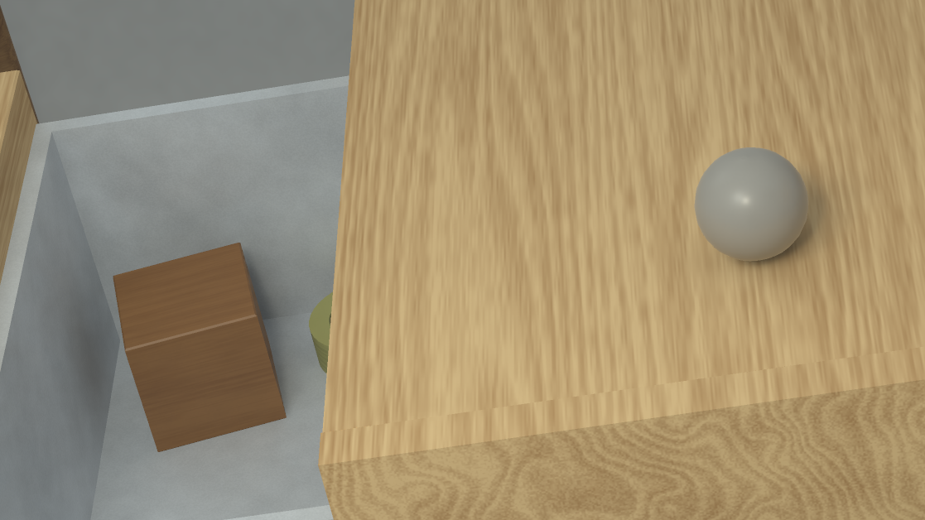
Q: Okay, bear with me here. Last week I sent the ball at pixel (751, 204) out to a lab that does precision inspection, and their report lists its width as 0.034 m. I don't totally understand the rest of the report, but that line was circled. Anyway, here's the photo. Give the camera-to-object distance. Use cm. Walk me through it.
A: Physical size = 3.4 cm (as stated)
Edge pixels: (700, 178), (802, 229)
Size in the image = sqrt((802 - 700)**2 + (229 - 178)**2) = 114 px
Focal length ~ 3010 px
Depth = focal length * physical size / size in the image = 3010 * 3.4 / 114 = 89.8 cm
